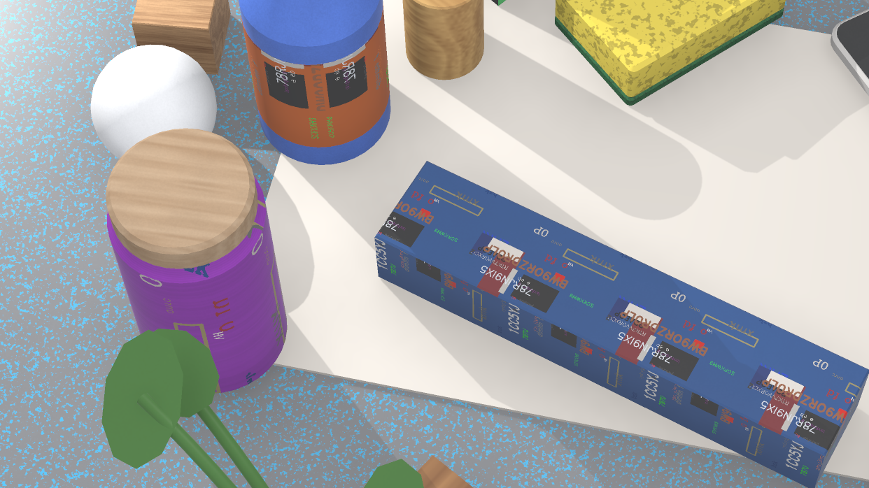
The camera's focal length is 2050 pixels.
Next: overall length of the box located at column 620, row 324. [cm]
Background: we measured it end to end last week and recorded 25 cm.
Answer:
25
